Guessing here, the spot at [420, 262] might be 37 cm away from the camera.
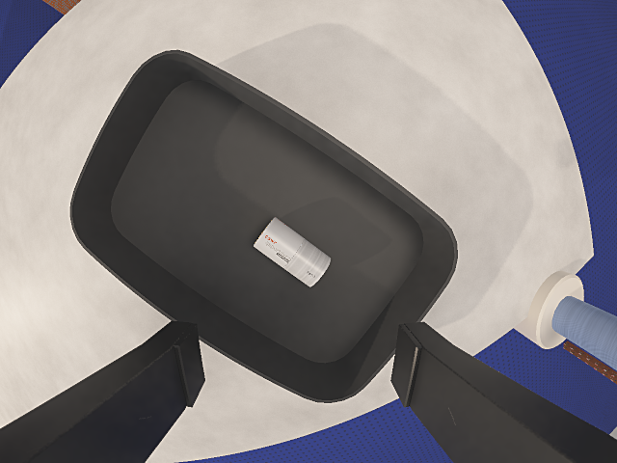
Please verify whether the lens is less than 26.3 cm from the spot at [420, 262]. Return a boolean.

True

